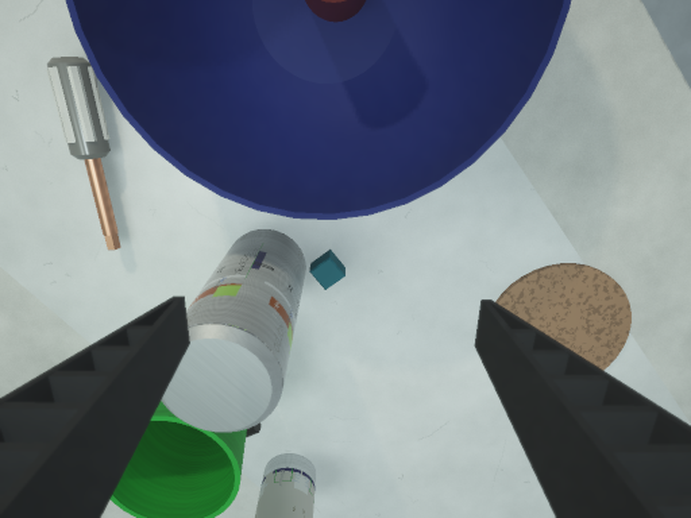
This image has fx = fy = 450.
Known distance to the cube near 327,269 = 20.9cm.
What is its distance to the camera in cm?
20.9 centimetres
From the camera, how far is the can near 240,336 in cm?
around 12.6 centimetres
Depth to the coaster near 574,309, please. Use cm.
around 22.8 centimetres
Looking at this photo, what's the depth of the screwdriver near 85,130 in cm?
around 18.3 centimetres
